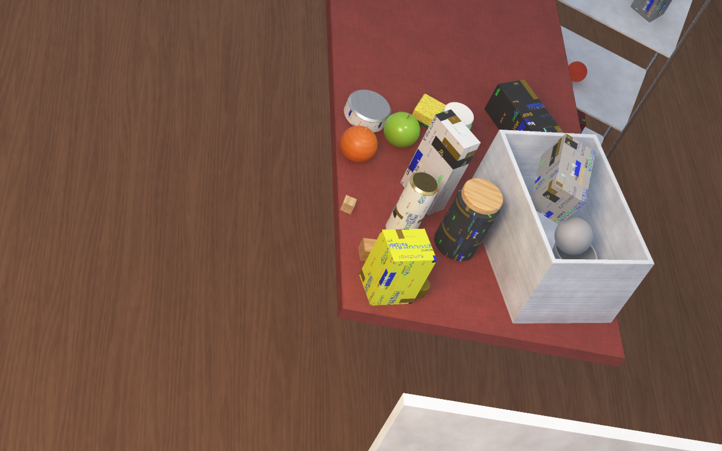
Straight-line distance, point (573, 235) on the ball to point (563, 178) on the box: 0.1 m.
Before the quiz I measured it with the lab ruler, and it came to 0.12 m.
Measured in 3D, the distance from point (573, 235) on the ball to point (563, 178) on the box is 0.12 m.
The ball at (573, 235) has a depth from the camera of 2.98 m.
